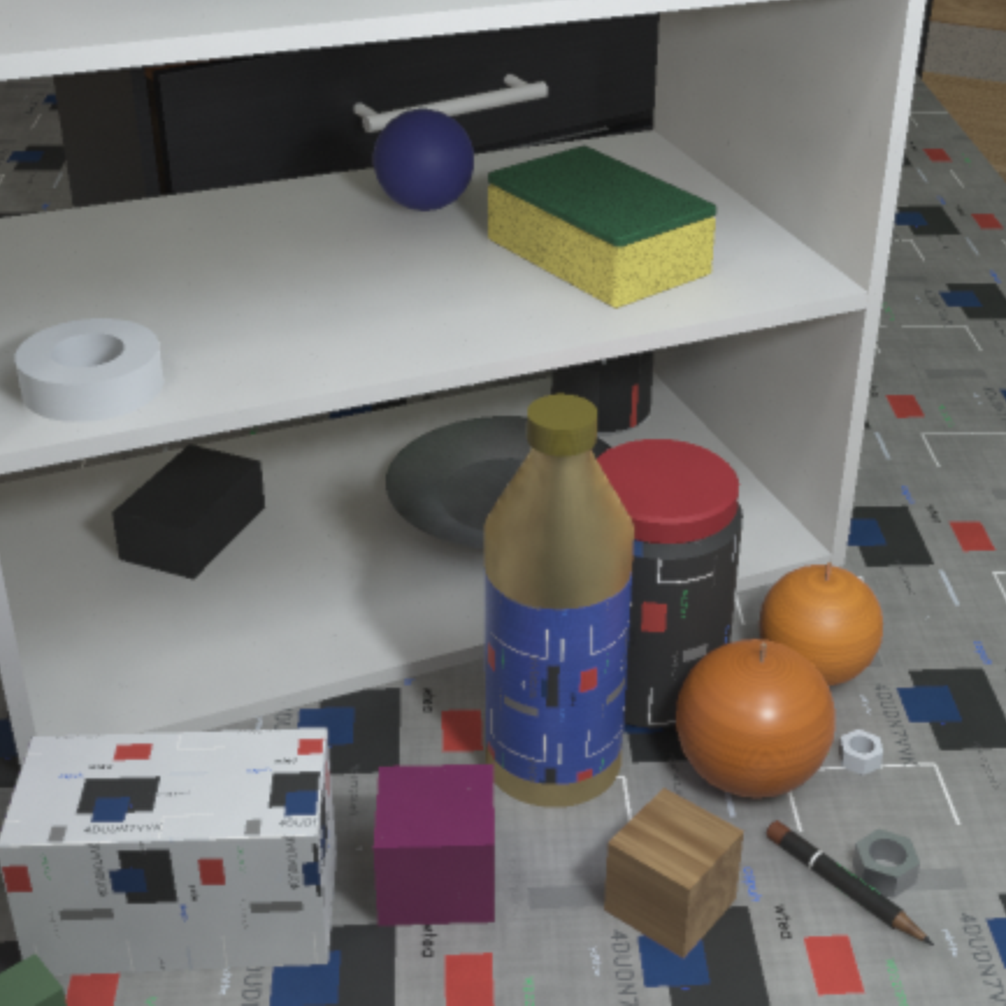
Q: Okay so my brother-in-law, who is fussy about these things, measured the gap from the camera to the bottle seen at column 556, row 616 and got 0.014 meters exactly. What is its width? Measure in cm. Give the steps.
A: 0.014 meters can't be right, so I'll go by the picture.
Depth ≈ 69.0 cm
Edges: (486, 601), (628, 601)
Apparent span = 628 - 486 = 142 px
Focal length ≈ 1560 px
Real span = depth · apparent span / focal length = 69.0 · 142 / 1560 = 6.3 cm
